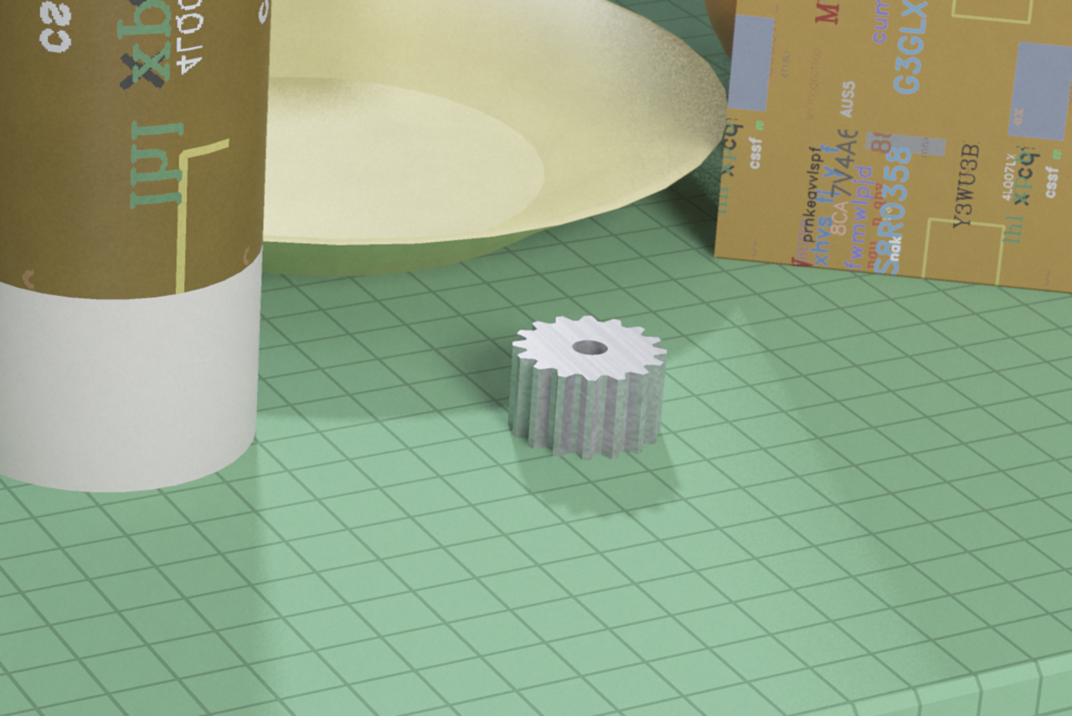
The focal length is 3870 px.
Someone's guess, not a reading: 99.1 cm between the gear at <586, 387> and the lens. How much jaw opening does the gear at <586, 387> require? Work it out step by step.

Depth ~ 76.2 cm
Endpoints: (510, 383), (662, 393)
Apparent span = sqrt((662 - 510)**2 + (393 - 383)**2) = 152 px
Real span = depth * apparent span / focal length = 76.2 * 152 / 3870 = 3.0 cm
